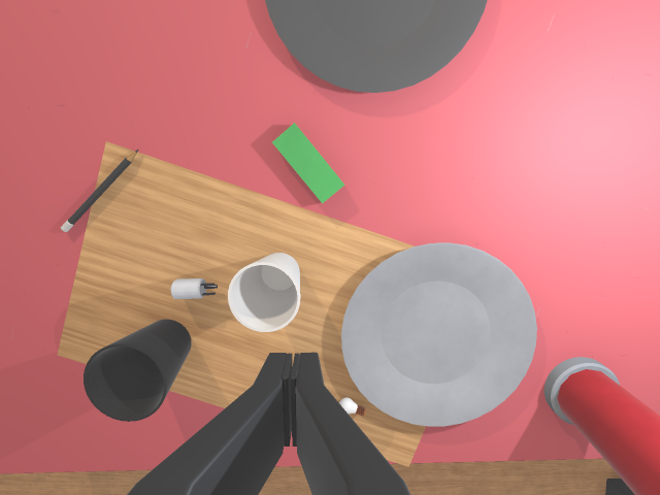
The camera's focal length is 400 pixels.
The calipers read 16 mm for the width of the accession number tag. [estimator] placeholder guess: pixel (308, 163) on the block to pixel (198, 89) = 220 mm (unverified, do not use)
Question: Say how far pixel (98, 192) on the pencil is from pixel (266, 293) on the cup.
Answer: 245 mm

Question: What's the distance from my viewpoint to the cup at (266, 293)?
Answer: 503 mm

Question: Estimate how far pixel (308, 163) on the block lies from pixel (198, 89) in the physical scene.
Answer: 162 mm

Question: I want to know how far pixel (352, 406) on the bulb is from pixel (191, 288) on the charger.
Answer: 262 mm

